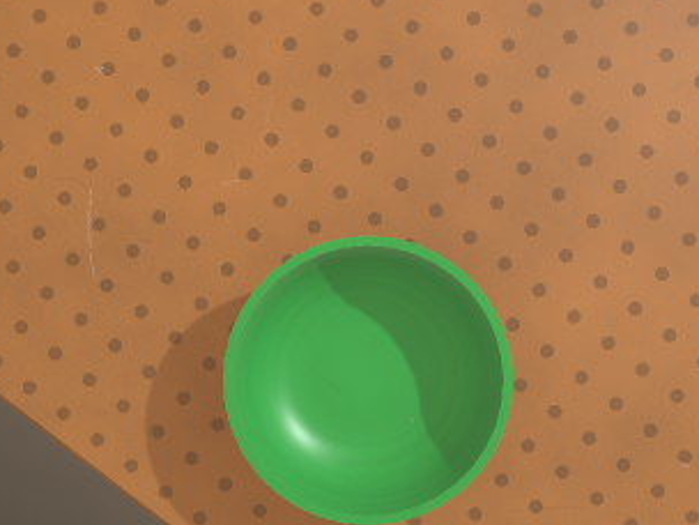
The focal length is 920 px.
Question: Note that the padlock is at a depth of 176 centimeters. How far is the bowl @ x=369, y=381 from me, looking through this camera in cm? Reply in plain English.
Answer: About 30.1 centimeters.

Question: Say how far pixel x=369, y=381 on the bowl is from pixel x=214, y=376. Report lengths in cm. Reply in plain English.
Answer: Roughly 5.1 centimeters.

